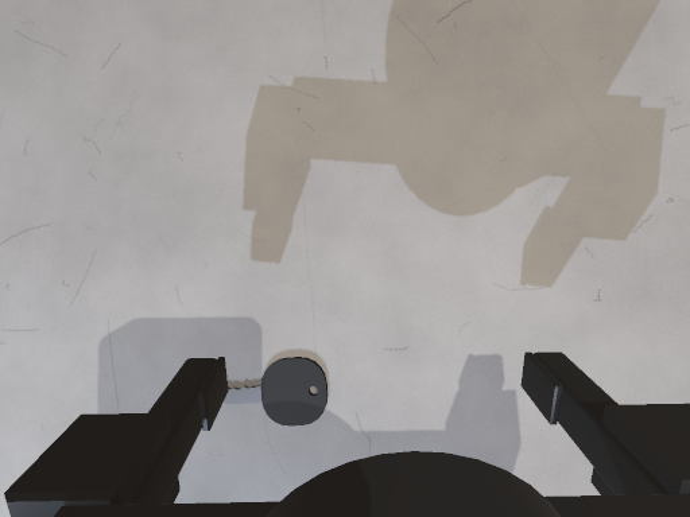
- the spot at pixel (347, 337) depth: 16.7 cm
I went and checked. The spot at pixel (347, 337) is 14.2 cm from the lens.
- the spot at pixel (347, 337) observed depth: 14.2 cm
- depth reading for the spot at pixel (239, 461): 14.4 cm
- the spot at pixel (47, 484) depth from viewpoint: 6.2 cm
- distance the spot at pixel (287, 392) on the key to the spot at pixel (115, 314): 7.3 cm
